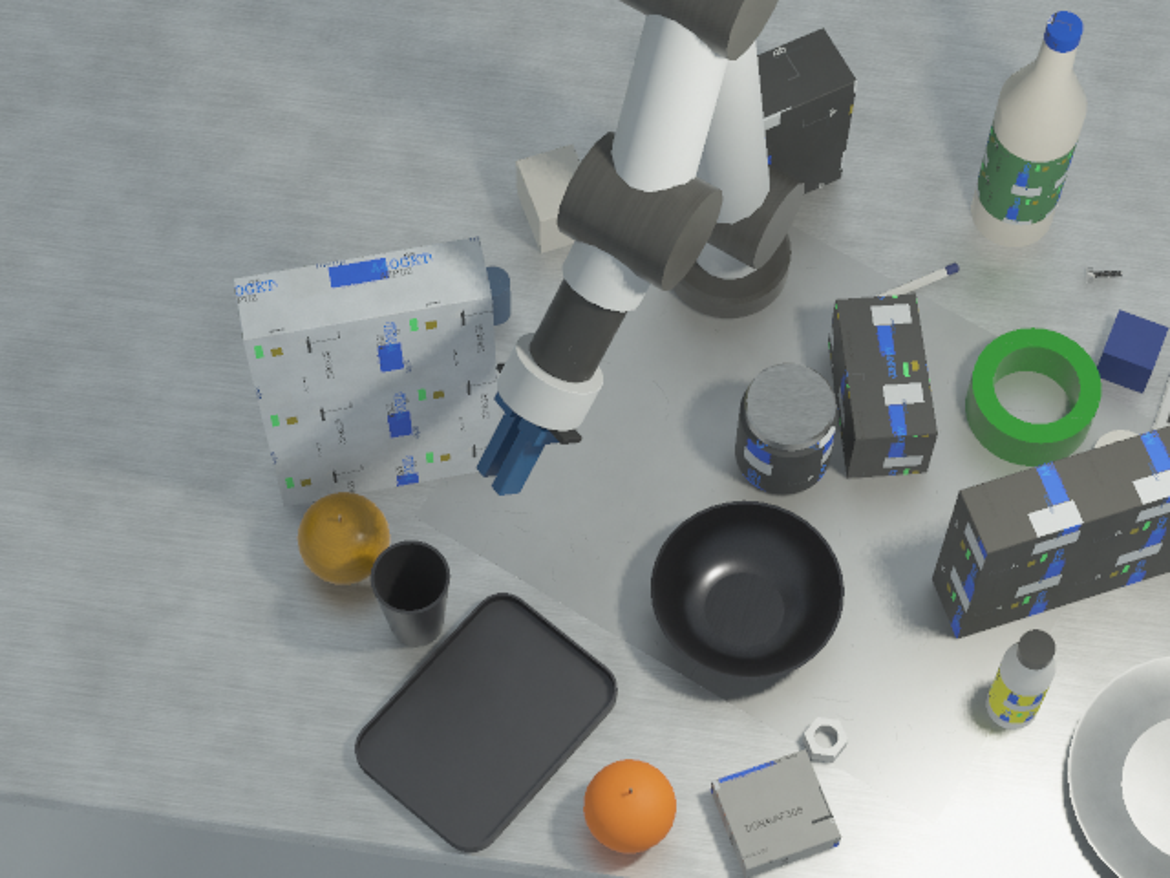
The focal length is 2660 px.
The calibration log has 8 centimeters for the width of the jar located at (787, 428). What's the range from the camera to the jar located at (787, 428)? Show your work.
Actual size = 8.0 cm (as stated)
Endpoints: (739, 423), (834, 434)
Size in pixels = √((834 − 739)² + (434 − 423)²) = 96 px
Distance from the camera = focal length × actual size / size in pixels = 2660 × 8.0 / 96 = 221.7 cm
